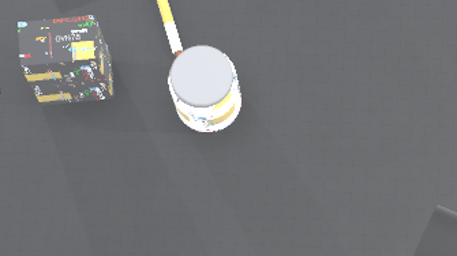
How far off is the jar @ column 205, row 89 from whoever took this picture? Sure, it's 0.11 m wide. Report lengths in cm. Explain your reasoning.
Real span ≈ 11.0 cm (as stated)
Endpoints: (173, 99), (236, 78)
Span in the image = sqrt((236 - 173)^2 + (99 - 78)^2) = 66 px
Focal length ≈ 2240 px
Distance from the camera = focal length * real span / span in the image = 2240 * 11.0 / 66 = 373.3 cm
